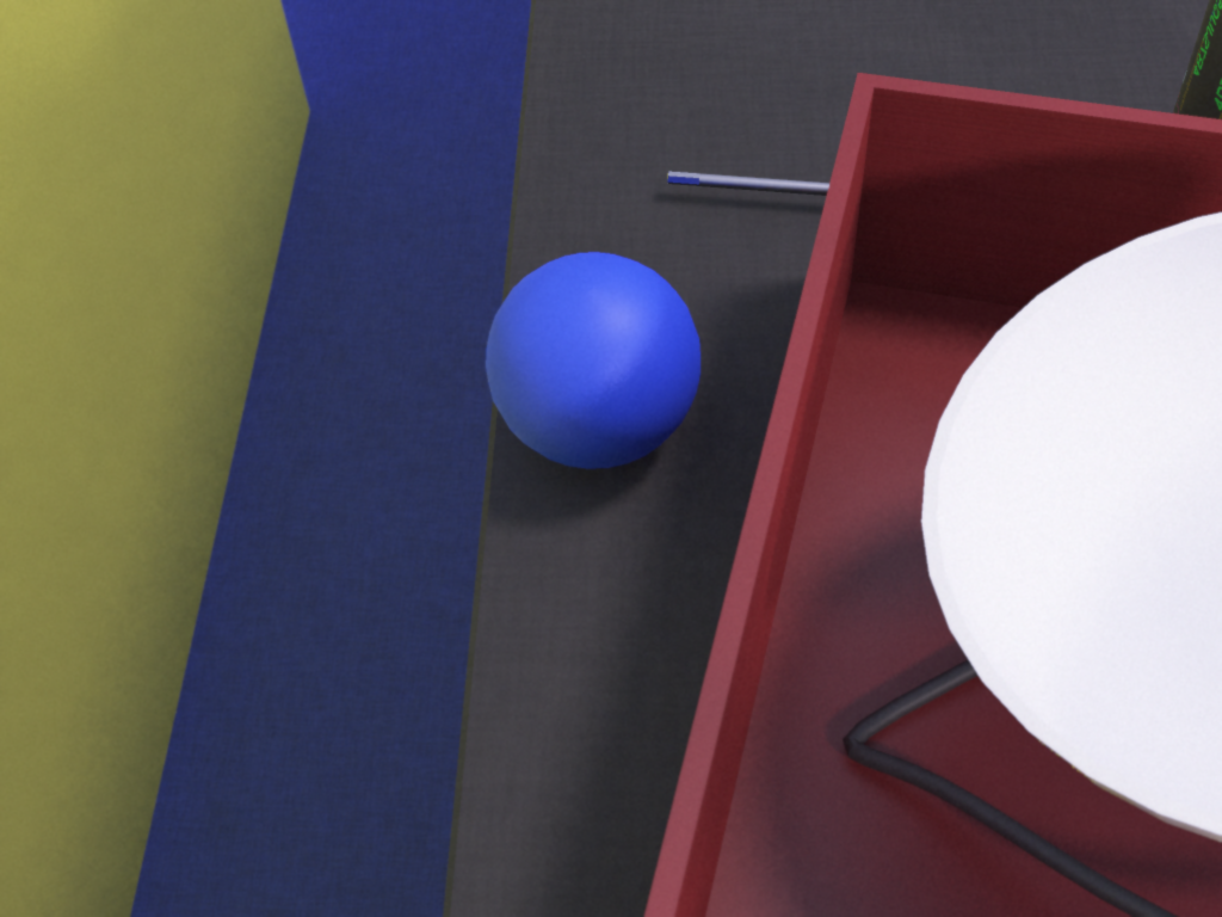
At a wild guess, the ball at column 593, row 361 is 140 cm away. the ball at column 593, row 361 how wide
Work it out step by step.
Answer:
Distance ≈ 38.4 cm
Edges: (517, 284), (669, 436)
Apparent span = √((669 - 517)² + (436 - 284)²) = 215 px
Focal length ≈ 1500 px
Physical span = distance · apparent span / focal length = 38.4 · 215 / 1500 = 5.5 cm
